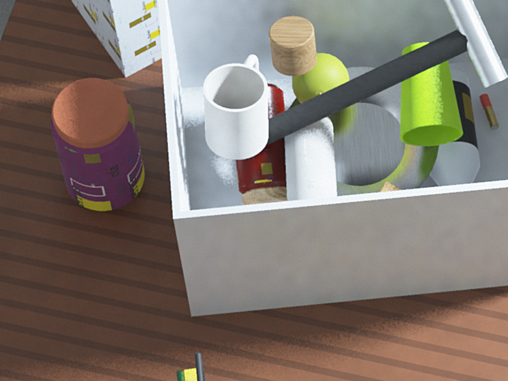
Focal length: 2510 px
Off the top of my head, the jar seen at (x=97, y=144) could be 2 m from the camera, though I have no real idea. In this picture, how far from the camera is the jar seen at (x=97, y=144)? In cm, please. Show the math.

Actual size ≈ 8.8 cm
Edges: (57, 154), (137, 134)
Apparent size = √((137 - 57)² + (154 - 134)²) = 82 px
Distance = focal length · actual size / apparent size = 2510 · 8.8 / 82 = 269.4 cm
